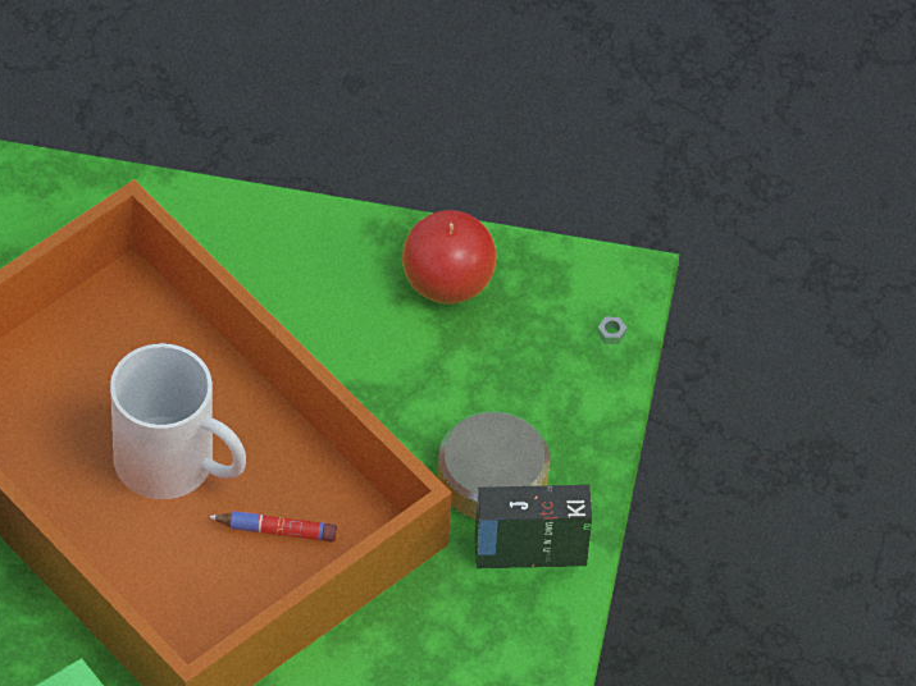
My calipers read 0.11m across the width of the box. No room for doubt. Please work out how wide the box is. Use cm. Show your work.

Real span ≈ 11.0 cm (from the question)
Answer: 11.0 cm
